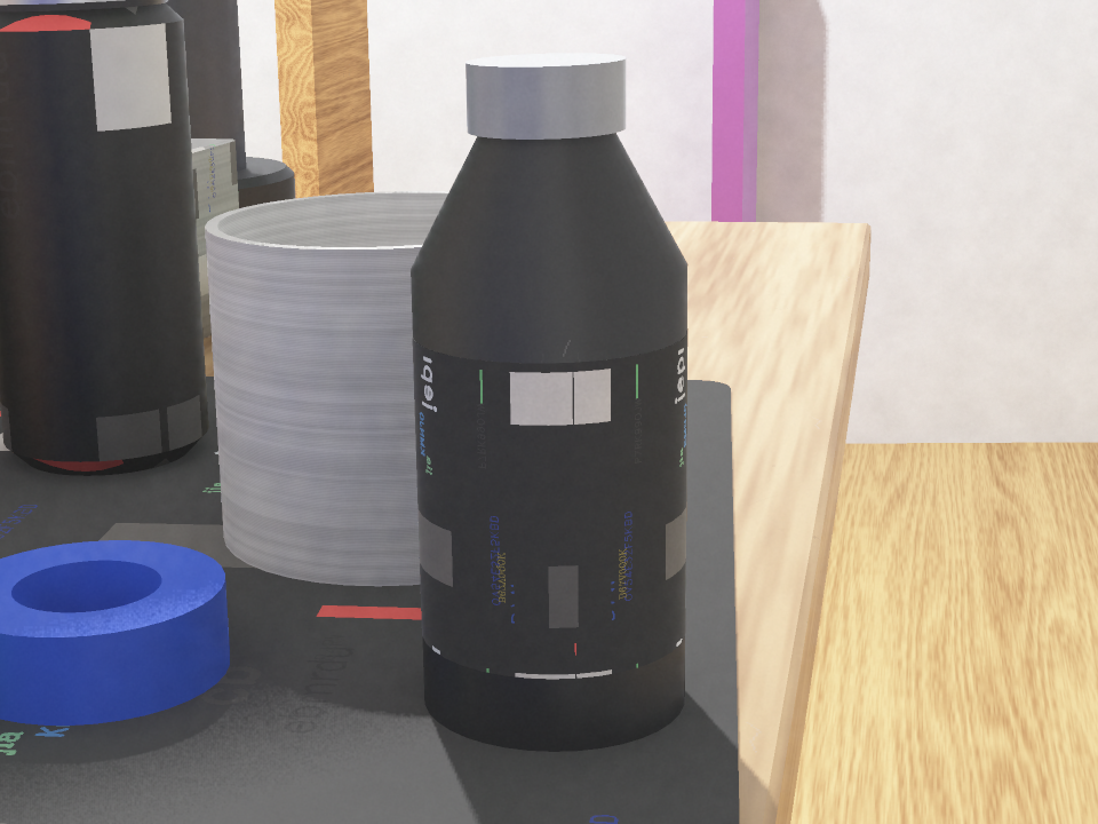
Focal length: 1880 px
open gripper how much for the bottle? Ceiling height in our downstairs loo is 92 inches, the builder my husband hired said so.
2 inches
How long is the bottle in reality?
5.2 inches
